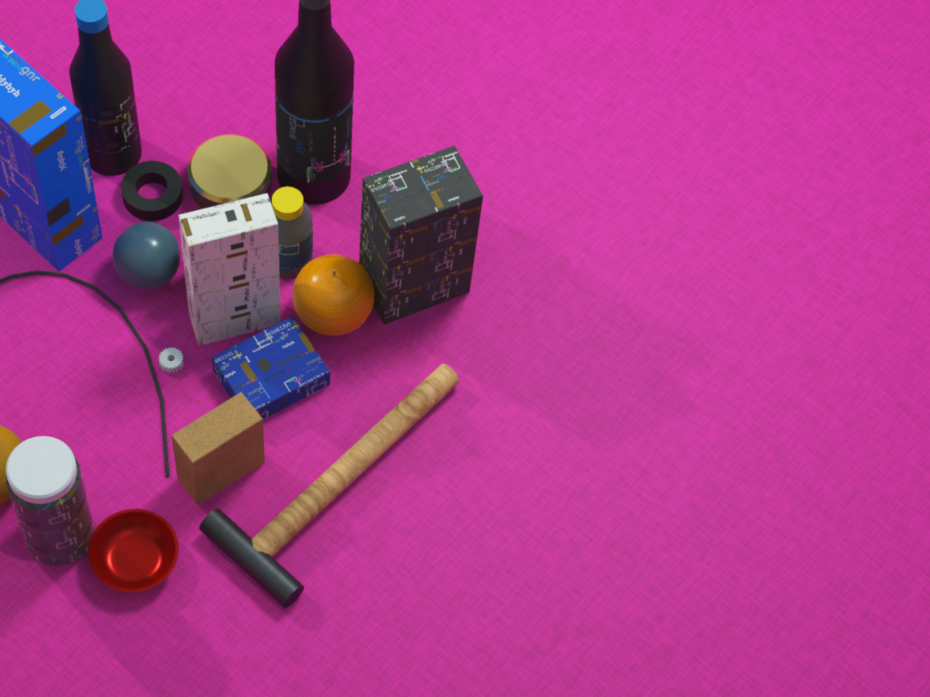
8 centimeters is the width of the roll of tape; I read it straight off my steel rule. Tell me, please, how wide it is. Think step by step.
Real size: about 8.0 cm (from the question)
No estimate is needed, so the answer is 8.0 cm.
